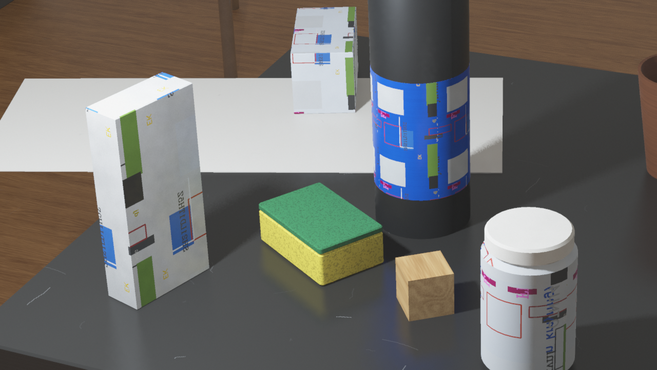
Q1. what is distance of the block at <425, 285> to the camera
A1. 141 centimetres

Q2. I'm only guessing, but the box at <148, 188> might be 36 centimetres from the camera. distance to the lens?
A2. 143 centimetres

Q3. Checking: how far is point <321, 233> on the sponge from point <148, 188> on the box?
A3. 16 centimetres

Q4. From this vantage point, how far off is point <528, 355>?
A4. 132 centimetres

